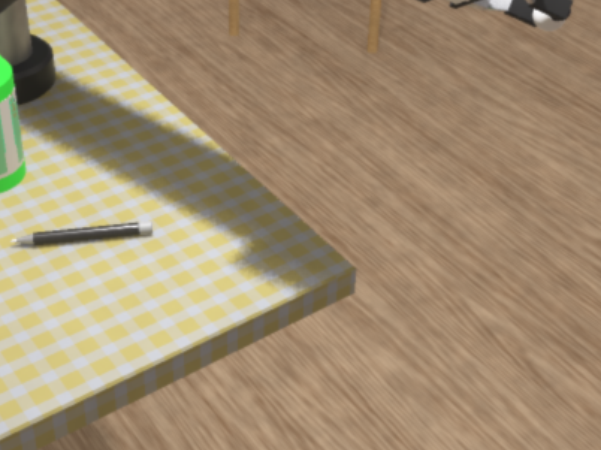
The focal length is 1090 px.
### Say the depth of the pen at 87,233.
The depth is 87.2 cm.

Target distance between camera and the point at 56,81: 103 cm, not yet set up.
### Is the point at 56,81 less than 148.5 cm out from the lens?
yep

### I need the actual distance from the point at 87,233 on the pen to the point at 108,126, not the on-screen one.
The distance is about 16.6 cm.

